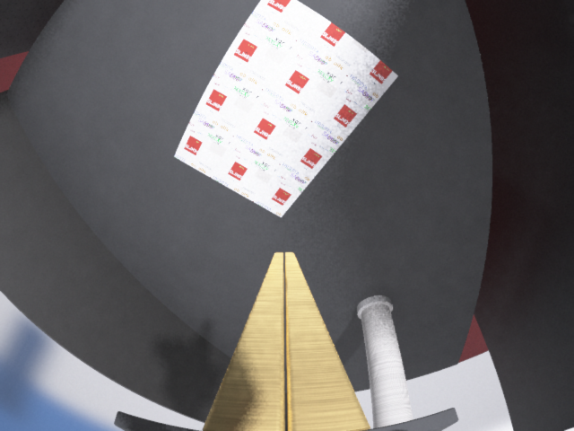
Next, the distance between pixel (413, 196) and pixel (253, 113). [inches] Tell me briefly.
Measured in 3D, the distance from pixel (413, 196) to pixel (253, 113) is 11.6 inches.
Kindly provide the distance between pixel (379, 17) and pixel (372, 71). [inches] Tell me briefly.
Straight-line distance, pixel (379, 17) to pixel (372, 71): 3.1 inches.
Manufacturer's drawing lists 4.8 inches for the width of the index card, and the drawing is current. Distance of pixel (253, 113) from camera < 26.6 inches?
yes
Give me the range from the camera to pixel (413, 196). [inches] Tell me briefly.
Pixel (413, 196) sits 16.2 inches from the camera.
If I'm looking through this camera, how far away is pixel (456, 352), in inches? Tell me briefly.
Seen from the camera, pixel (456, 352) lies at a depth of 32.1 inches.
